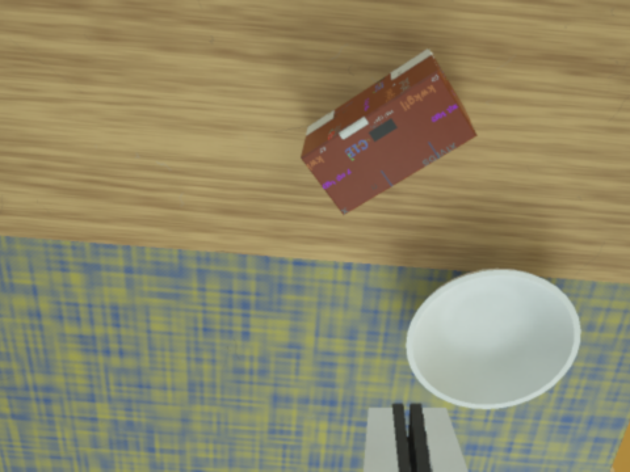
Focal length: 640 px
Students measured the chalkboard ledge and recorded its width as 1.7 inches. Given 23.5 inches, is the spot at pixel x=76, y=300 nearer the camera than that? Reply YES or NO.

YES

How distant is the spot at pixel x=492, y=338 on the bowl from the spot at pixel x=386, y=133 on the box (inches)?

Around 5.8 inches.

